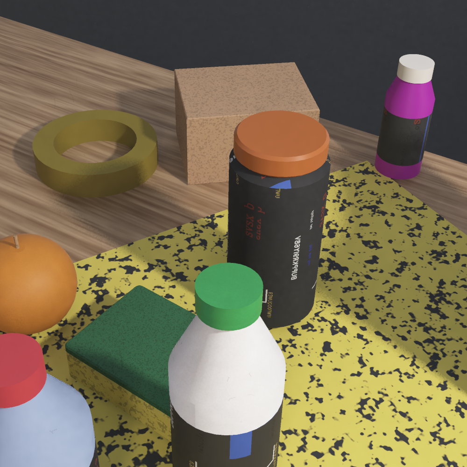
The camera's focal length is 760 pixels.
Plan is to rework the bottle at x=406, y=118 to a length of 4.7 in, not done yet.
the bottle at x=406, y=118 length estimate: 4.4 in
